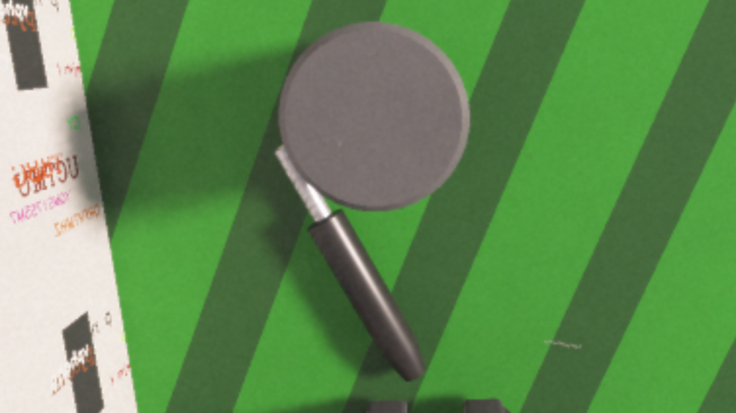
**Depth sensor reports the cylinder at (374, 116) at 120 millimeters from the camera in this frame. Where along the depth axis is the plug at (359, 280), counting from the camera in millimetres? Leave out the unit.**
172

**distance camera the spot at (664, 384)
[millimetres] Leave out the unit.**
182

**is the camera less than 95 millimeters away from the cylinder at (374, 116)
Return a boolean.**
False

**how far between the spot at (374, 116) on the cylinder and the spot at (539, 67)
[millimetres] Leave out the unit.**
65

